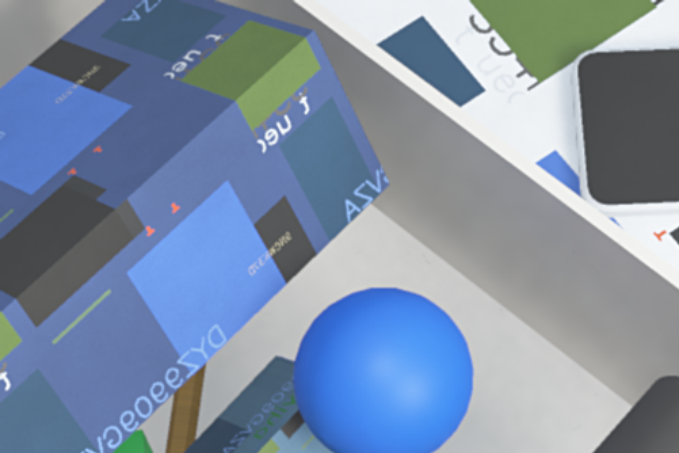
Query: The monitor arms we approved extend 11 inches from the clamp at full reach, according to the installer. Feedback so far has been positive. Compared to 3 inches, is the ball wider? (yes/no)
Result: no
